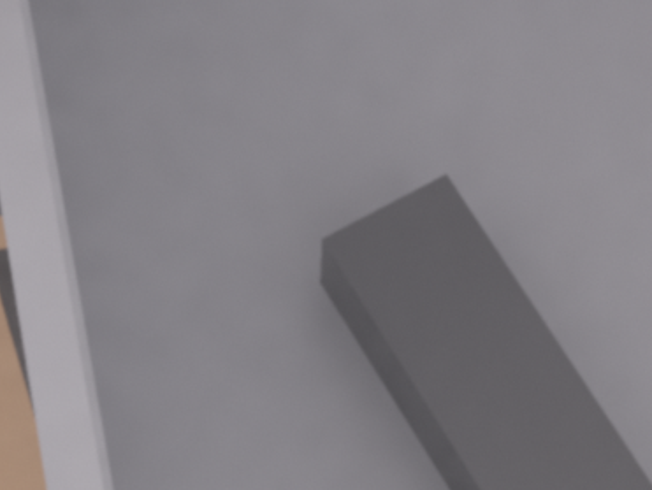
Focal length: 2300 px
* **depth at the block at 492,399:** 43.3 cm
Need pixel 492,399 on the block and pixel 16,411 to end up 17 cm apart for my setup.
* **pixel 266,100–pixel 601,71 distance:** 7.1 cm
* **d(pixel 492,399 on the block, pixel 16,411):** 18.1 cm
